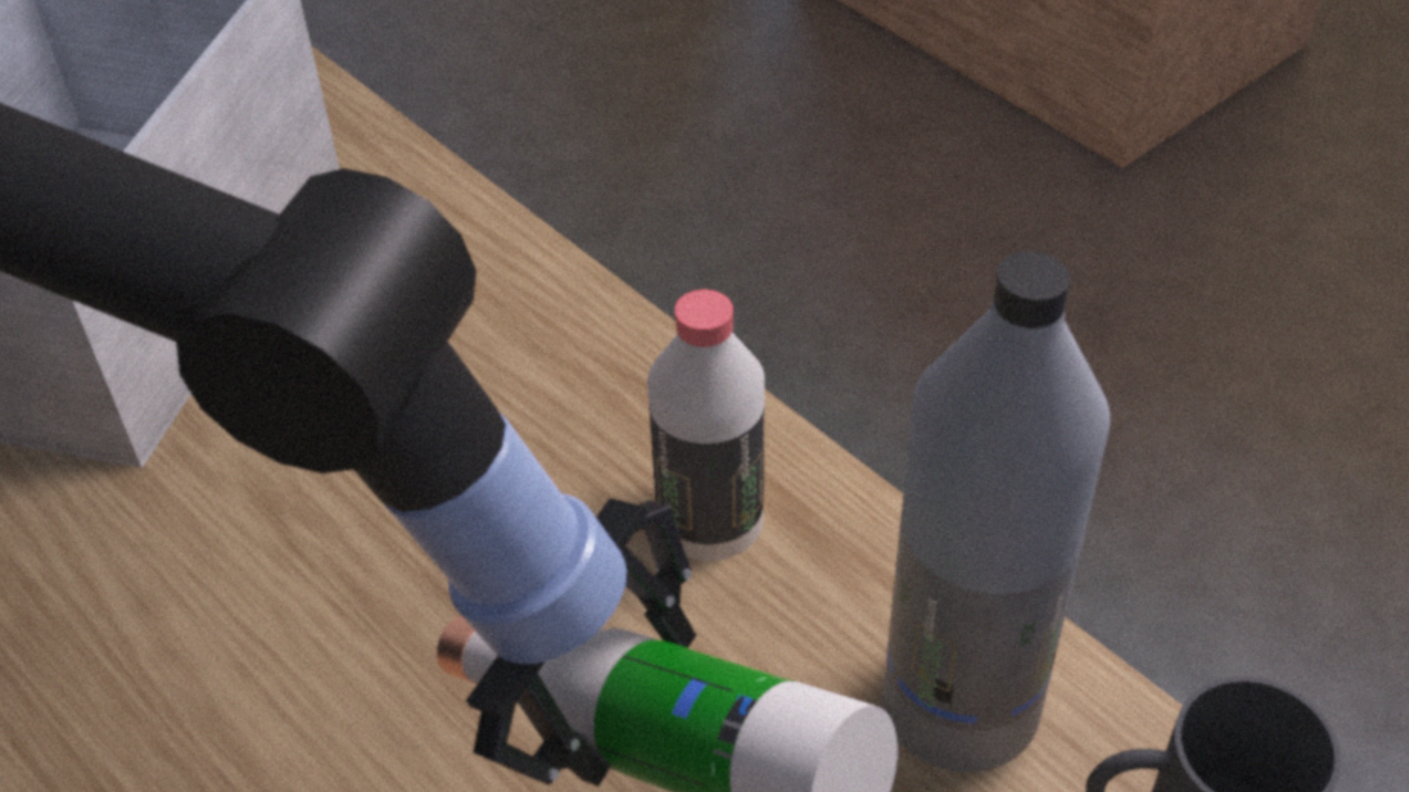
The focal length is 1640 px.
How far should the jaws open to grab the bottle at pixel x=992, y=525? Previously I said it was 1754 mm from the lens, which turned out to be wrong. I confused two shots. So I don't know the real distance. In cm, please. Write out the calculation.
Depth ≈ 74.3 cm
Edges: (903, 501), (1086, 520)
Span in pixels = √((1086 - 903)² + (520 - 501)²) = 184 px
Actual span = depth × span in pixels / focal length = 74.3 × 184 / 1640 = 8.3 cm
